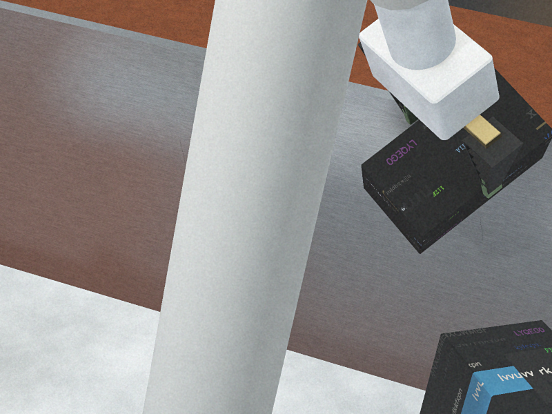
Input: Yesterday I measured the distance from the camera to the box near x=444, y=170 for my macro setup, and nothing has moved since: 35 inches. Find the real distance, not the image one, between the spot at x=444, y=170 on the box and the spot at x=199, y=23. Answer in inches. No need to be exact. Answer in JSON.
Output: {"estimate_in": 159}
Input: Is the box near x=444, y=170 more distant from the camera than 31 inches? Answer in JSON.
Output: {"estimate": true}
